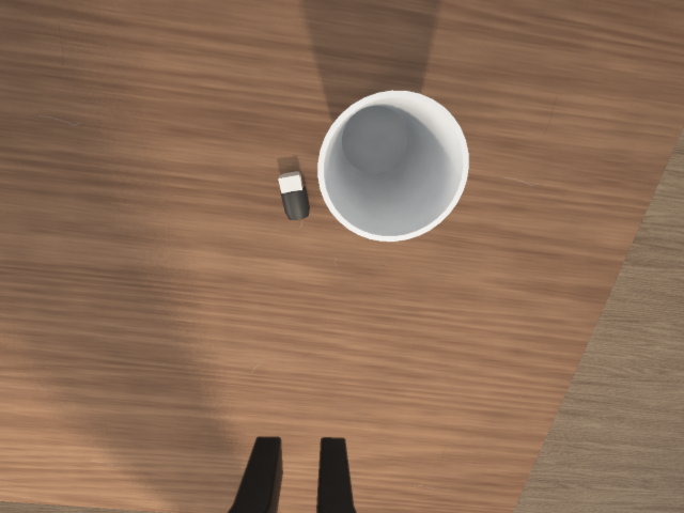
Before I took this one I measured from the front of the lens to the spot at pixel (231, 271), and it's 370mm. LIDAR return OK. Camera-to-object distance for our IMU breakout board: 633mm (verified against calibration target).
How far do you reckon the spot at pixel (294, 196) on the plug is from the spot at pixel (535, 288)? 232mm
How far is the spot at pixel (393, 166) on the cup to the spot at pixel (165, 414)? 336mm
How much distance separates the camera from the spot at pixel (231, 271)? 370mm
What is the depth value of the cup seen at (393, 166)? 332mm
